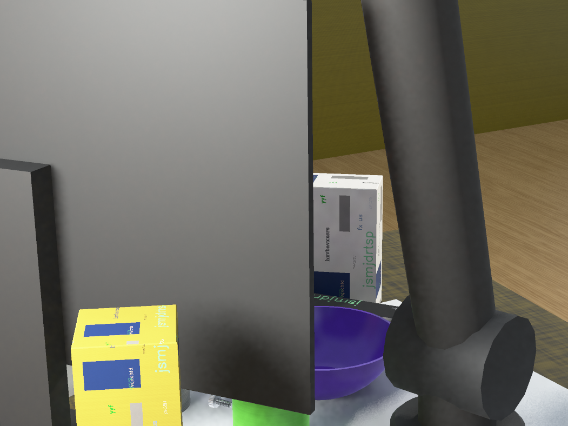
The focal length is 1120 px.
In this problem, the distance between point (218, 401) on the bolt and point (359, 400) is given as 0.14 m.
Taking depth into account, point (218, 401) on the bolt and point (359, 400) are 0.14 m apart.
